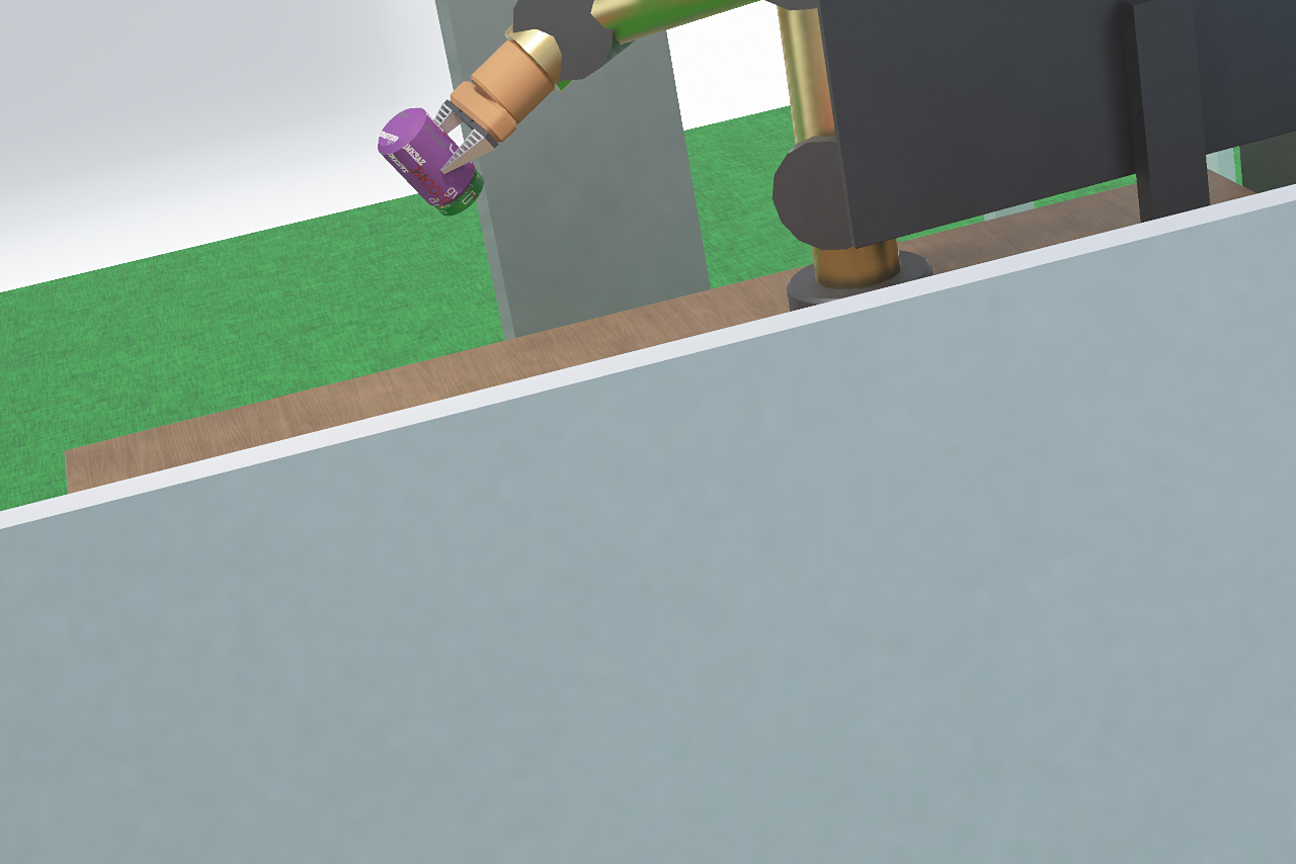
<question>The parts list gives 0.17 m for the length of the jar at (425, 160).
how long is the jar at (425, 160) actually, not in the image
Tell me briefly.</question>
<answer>0.17 m end to end.</answer>
